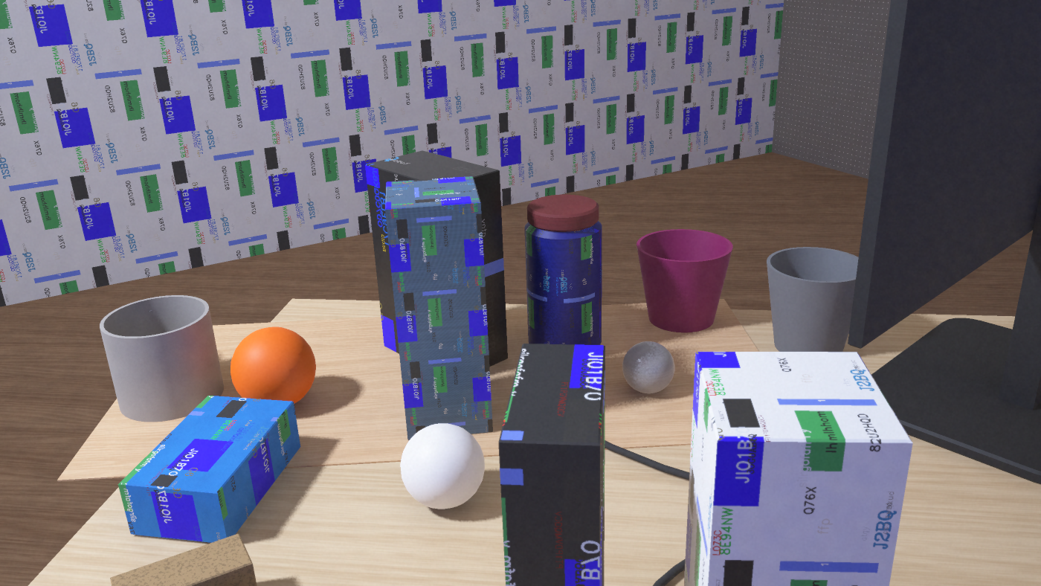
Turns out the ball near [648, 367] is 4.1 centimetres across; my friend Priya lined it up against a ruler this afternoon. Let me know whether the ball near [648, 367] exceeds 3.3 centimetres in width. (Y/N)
Y
